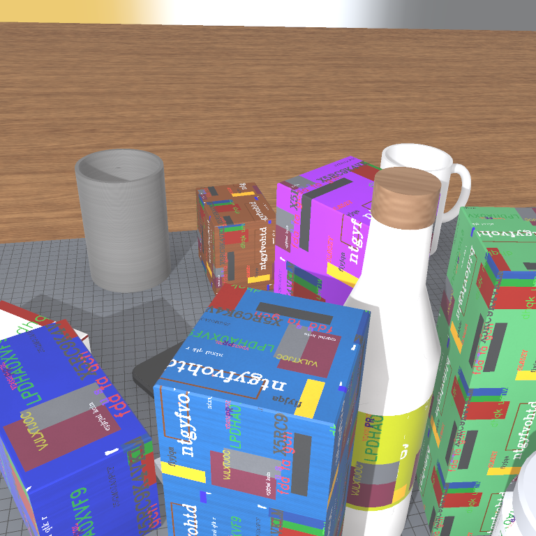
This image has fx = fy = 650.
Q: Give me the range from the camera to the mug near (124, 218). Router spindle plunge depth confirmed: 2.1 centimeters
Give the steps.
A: True span ≈ 13.1 cm
Edges: (117, 148), (128, 292)
Span in pixels = √((128 - 117)² + (292 - 148)²) = 144 px
Distance from the camera = focal length × true span / span in pixels = 650 × 13.1 / 144 = 59.1 cm
